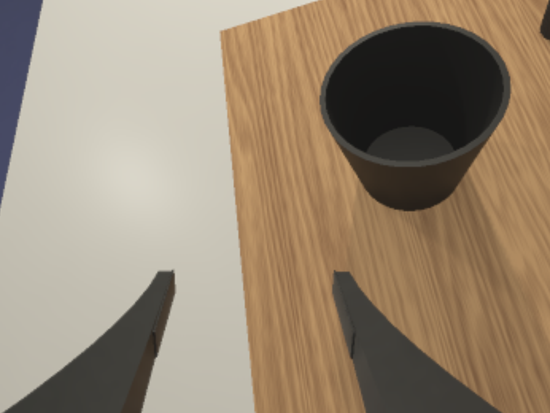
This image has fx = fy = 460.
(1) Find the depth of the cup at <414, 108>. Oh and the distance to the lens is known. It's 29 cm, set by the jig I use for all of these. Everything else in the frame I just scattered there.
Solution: 29 cm
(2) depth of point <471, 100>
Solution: 25.4 cm
